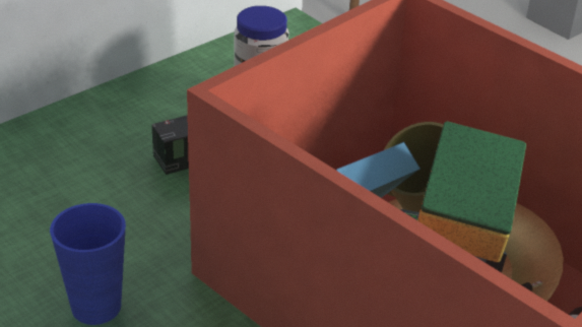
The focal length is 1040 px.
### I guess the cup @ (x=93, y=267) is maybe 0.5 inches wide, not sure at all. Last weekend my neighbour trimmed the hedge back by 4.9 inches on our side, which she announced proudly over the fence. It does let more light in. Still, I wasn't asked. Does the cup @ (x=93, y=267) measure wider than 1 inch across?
Yep

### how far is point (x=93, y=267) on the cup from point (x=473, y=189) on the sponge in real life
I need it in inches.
13.4 inches

